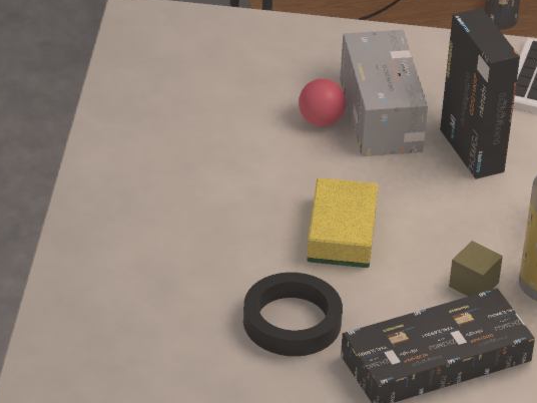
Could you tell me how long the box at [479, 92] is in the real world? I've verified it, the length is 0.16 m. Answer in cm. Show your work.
True span = 16.0 cm (your figure)
So the length is 16.0 cm.
